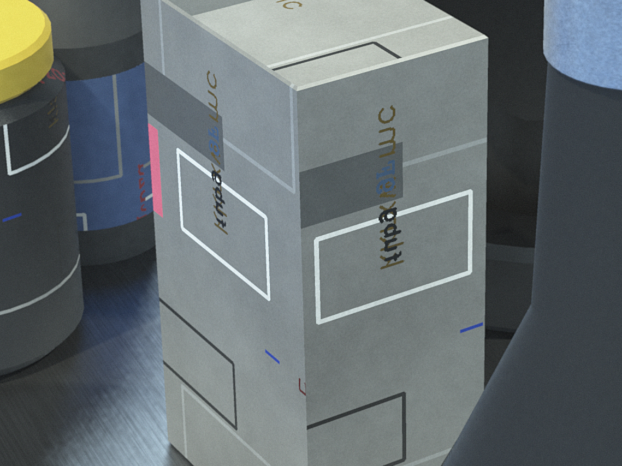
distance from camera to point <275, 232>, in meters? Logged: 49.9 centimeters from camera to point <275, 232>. 0.499 m.
